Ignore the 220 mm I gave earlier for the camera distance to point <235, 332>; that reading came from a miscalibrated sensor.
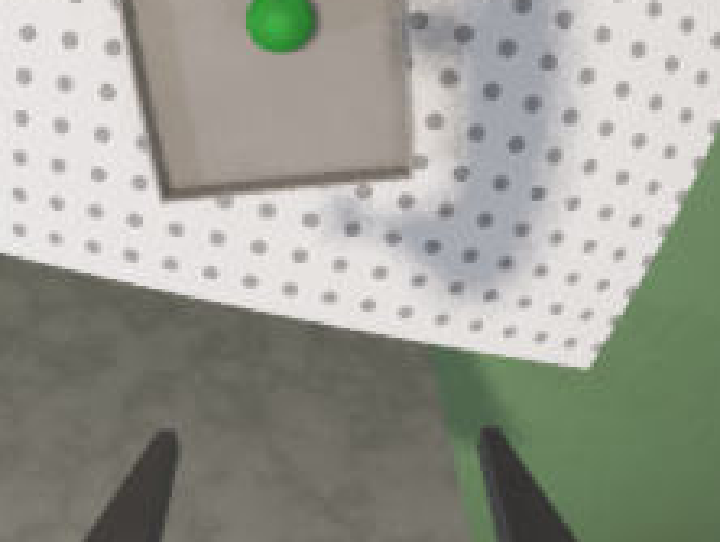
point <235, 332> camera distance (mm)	891
